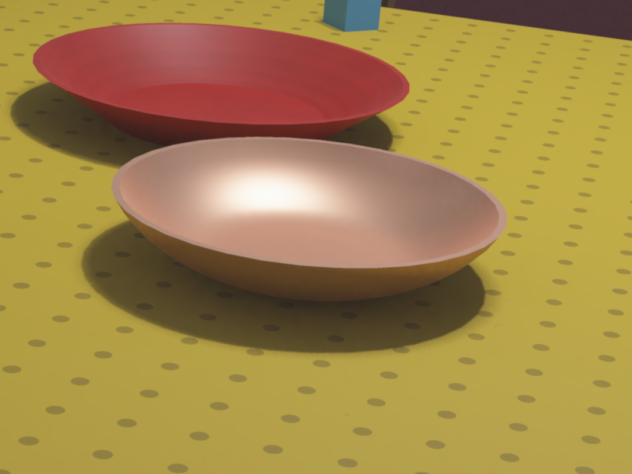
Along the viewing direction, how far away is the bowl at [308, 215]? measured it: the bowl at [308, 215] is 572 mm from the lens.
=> 572 mm
